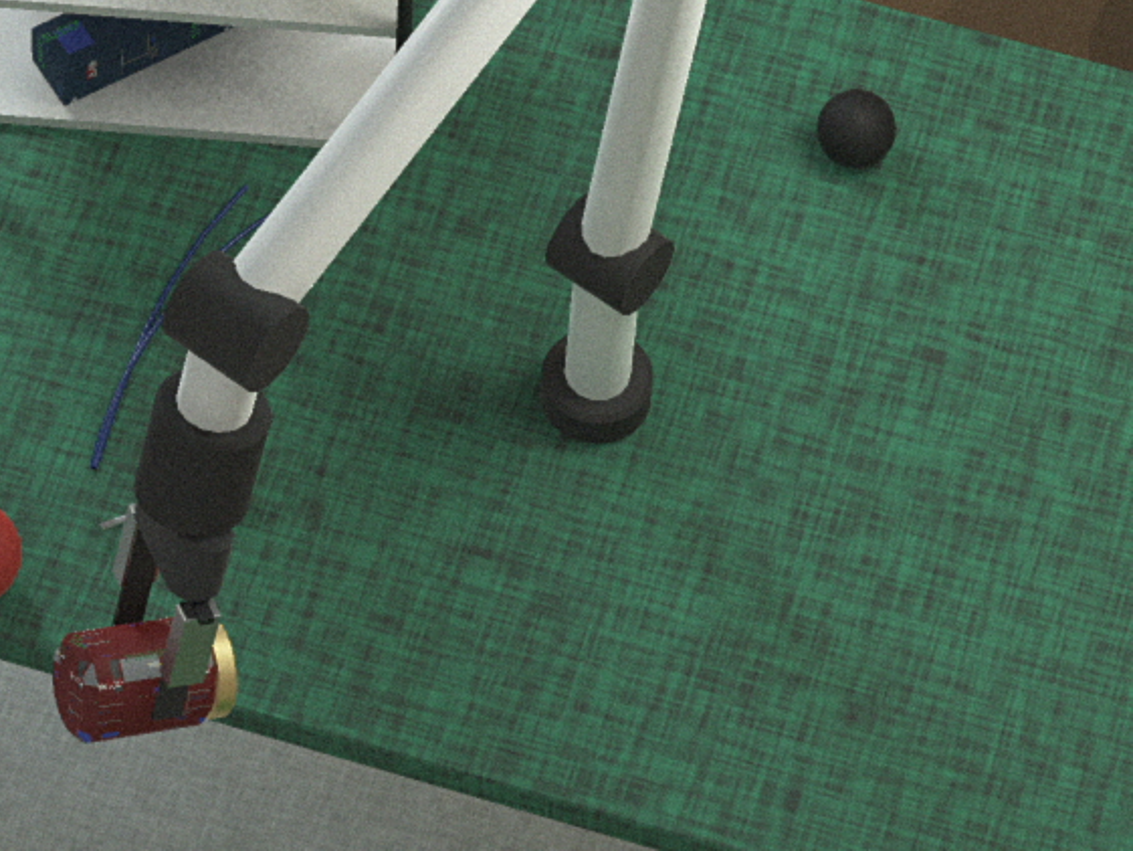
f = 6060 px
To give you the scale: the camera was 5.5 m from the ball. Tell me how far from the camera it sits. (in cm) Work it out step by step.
Depth ≈ 550.0 cm (your figure)
Answer: 550.0 cm
